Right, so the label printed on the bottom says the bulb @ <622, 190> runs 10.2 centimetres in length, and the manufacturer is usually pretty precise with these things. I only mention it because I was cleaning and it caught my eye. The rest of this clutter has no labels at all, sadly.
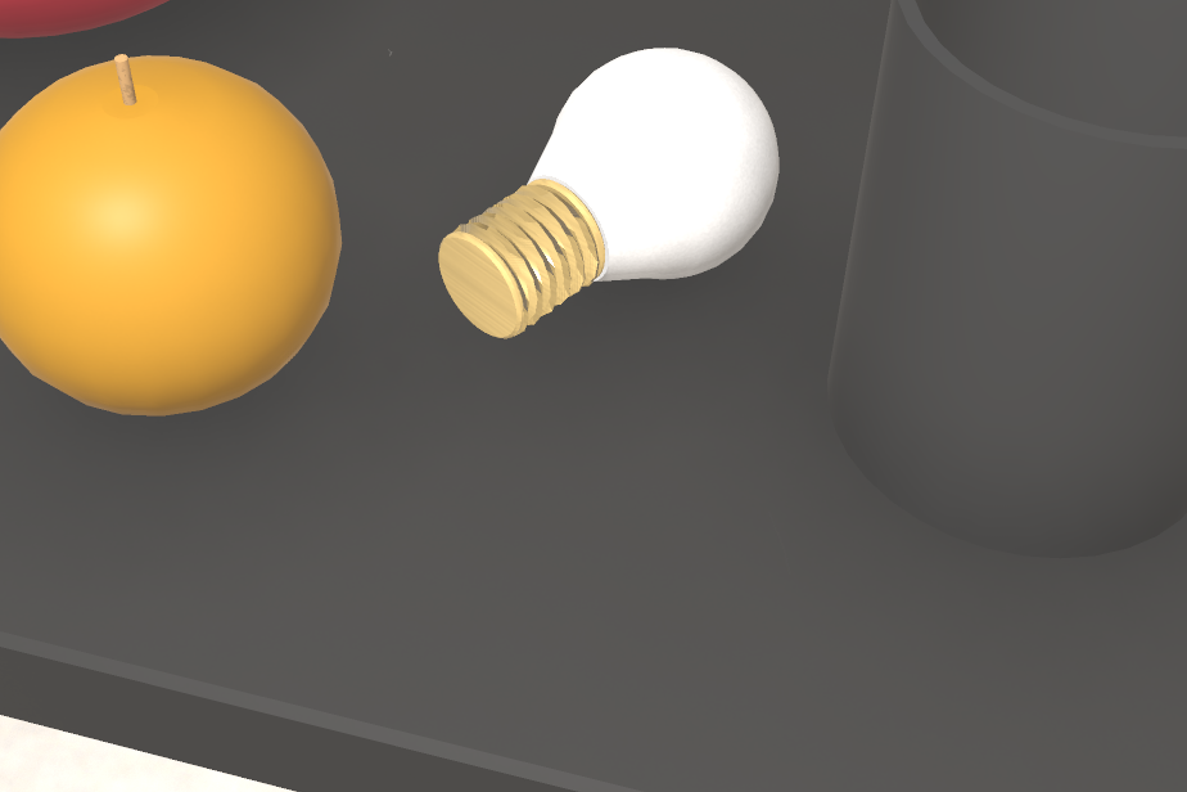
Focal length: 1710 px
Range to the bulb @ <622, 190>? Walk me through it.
Physical size = 10.2 cm (your figure)
Opposite edges: (509, 337), (739, 77)
Size in pixels = √((739 − 509)² + (337 − 77)²) = 347 px
Depth = focal length × physical size / size in pixels = 1710 × 10.2 / 347 = 50.3 cm
